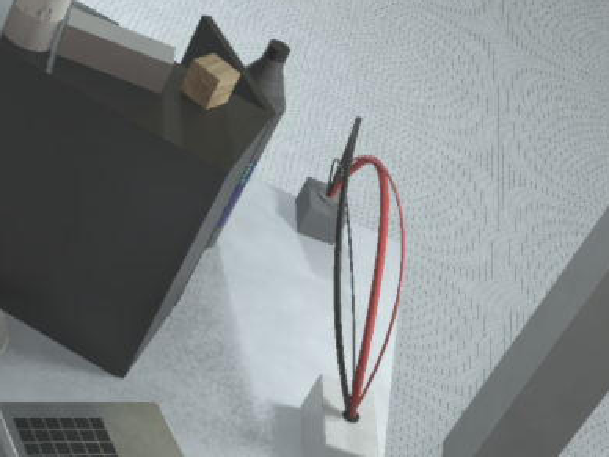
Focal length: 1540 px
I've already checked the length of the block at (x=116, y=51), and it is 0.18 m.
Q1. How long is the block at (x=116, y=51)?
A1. 0.18 m.

